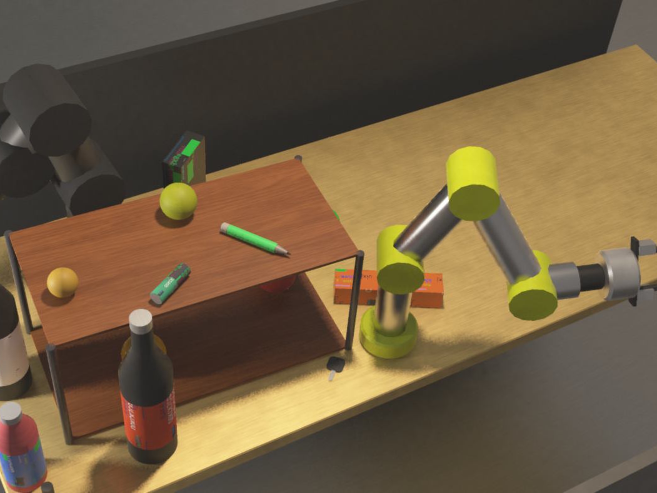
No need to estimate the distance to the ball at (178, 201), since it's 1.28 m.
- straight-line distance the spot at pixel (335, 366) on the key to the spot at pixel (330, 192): 0.33 m.
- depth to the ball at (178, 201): 1.28 m.
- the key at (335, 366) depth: 1.4 m.
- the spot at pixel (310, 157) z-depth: 1.68 m.
